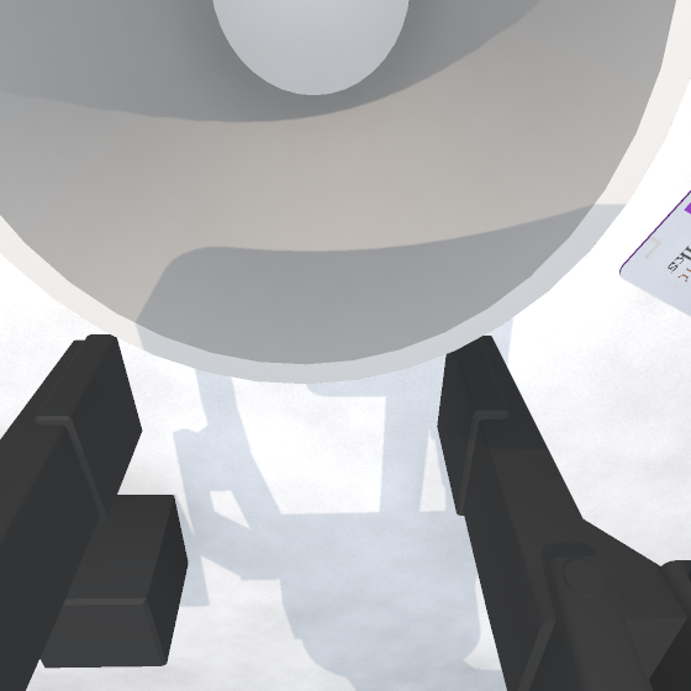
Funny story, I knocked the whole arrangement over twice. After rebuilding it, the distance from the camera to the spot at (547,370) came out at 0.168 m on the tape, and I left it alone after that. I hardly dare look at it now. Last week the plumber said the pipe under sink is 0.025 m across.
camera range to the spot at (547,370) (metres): 0.168
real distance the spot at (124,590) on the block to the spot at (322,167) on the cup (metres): 0.138
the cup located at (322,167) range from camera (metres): 0.093
